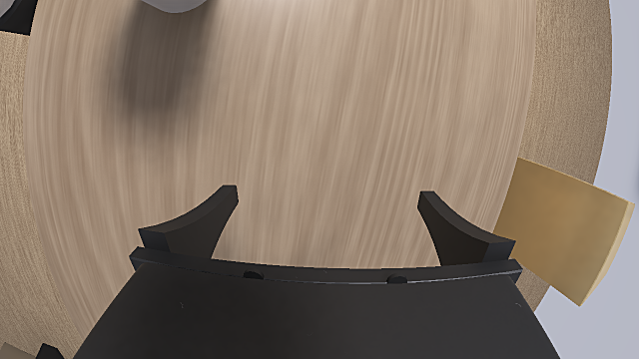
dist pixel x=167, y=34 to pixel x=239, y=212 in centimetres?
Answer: A string stretched from pixel x=167, y=34 to pixel x=239, y=212 would measure 15.6 centimeters.
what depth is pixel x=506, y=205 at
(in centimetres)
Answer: Along the camera's viewing axis, pixel x=506, y=205 is 82.5 centimeters out.
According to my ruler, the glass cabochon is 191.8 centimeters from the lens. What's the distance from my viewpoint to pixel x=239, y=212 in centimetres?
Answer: Measured from the camera, pixel x=239, y=212 is 21.2 centimeters away.
